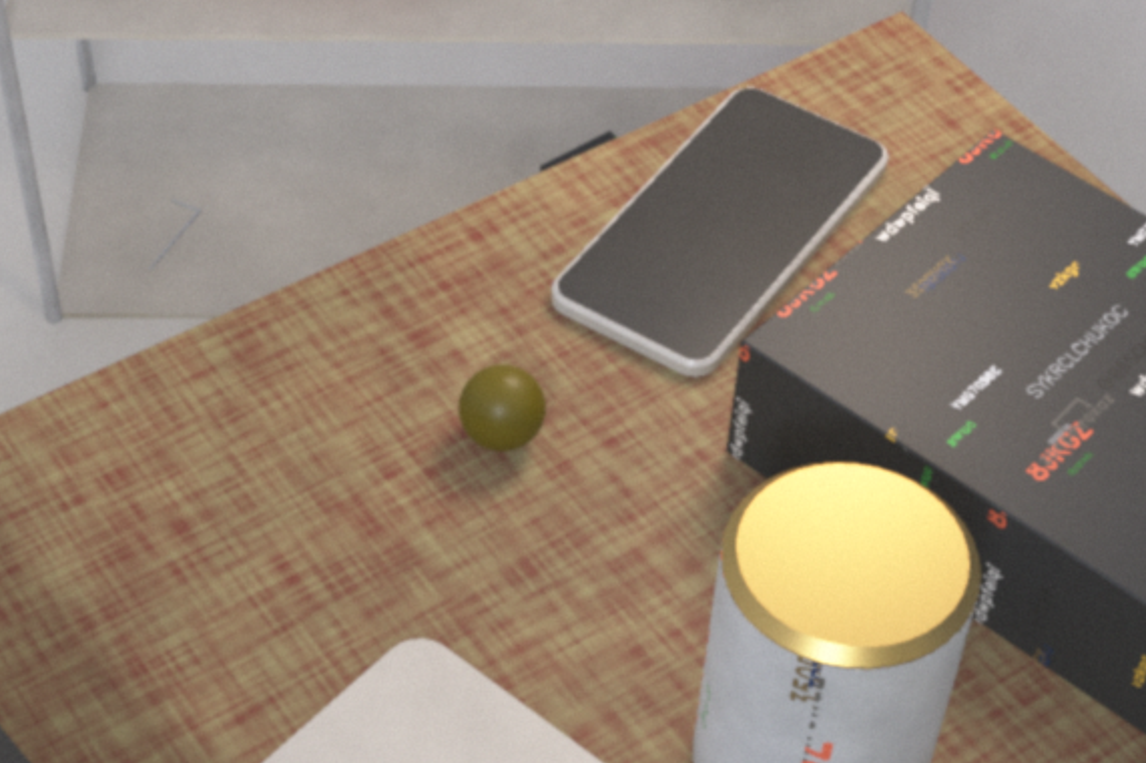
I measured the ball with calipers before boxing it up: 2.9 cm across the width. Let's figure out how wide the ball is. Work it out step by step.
Actual span = 2.9 cm (given)
So the width is 2.9 cm.
